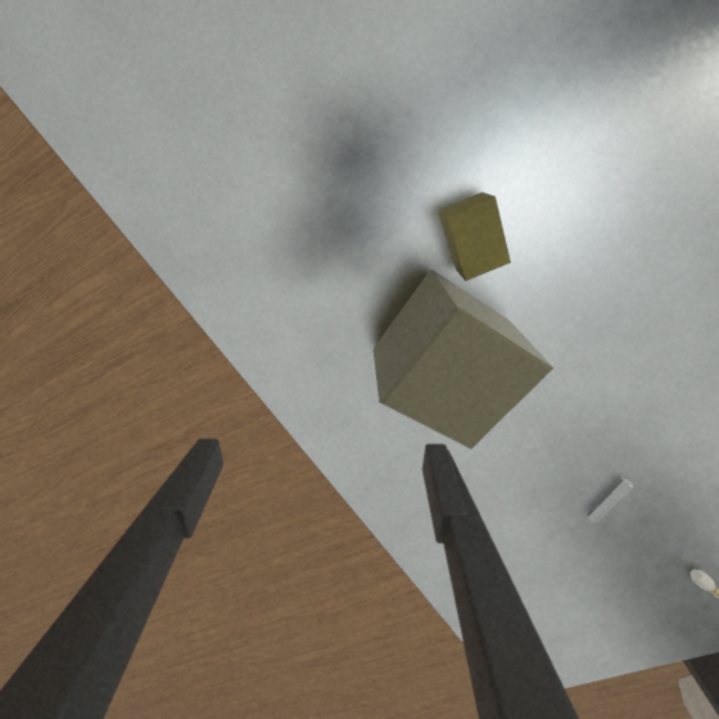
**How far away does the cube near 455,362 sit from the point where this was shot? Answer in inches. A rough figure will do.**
roughly 6 inches

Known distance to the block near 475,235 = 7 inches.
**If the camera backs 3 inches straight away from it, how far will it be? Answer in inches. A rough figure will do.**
10 inches

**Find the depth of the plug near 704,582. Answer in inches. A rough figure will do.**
roughly 13 inches

